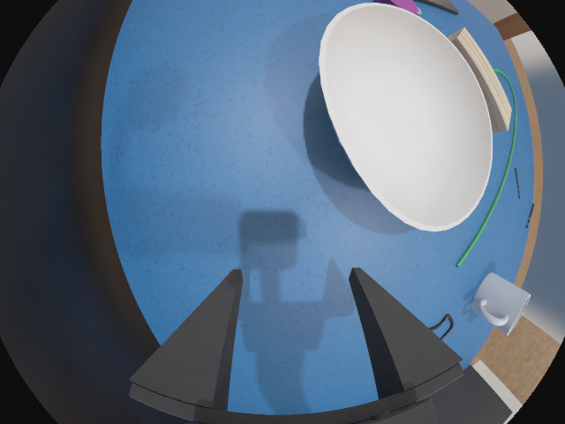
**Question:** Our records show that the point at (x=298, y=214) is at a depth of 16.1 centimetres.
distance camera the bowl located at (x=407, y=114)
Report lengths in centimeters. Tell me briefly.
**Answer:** 14.4 centimetres.

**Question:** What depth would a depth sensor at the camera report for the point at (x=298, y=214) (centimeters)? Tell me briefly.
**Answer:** 16.1 centimetres, going by the figure you gave.

